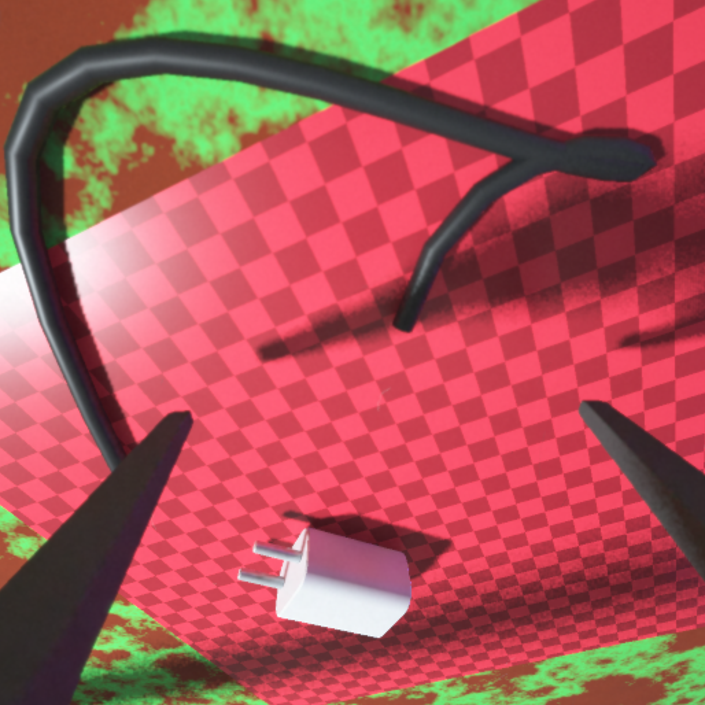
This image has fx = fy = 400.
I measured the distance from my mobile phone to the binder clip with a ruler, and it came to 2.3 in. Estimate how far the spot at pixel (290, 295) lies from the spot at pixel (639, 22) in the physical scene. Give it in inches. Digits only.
3.8

